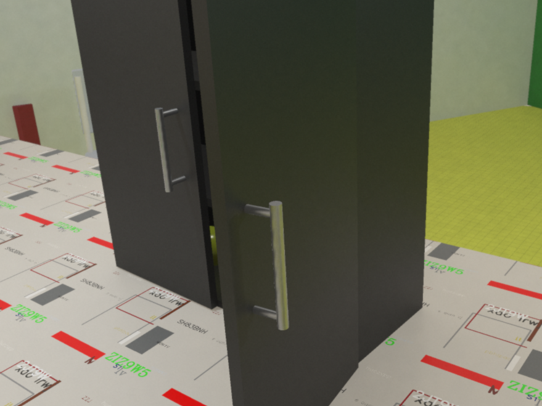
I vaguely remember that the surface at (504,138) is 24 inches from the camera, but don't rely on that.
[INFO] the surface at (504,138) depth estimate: 173 inches
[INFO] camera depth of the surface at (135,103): 38 inches
